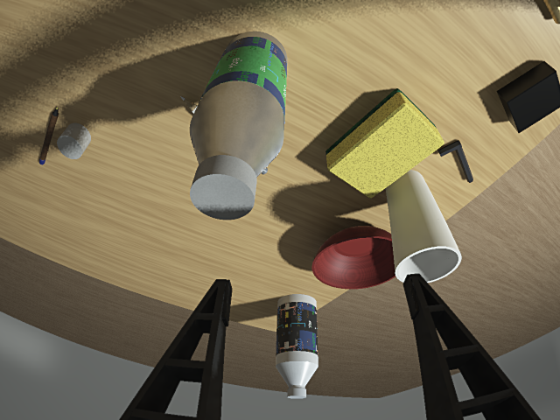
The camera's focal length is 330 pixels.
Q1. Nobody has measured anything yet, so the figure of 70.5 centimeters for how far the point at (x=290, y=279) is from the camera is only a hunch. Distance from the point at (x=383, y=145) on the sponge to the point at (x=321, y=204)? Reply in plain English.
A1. Just about 12.3 centimeters.

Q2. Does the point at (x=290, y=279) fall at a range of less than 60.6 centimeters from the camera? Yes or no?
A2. Yes

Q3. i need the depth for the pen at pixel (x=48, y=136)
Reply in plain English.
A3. Roughly 30.1 centimeters from the viewpoint.

